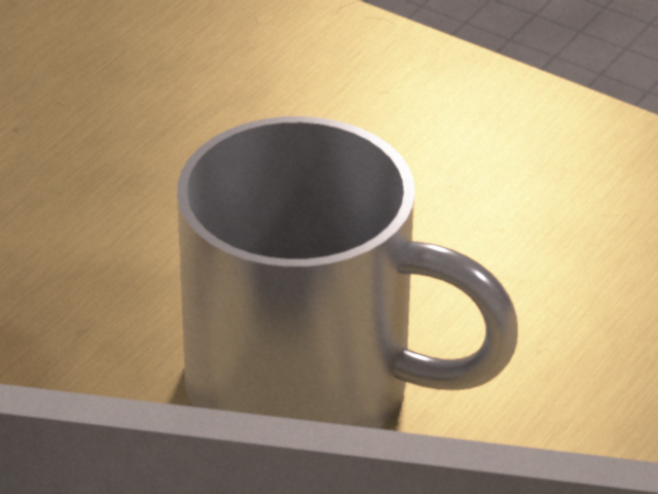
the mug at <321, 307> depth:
66.5 cm.
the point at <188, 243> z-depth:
67.3 cm.
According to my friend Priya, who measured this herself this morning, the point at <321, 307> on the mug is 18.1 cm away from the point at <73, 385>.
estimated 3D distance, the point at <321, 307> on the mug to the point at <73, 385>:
18.1 cm.
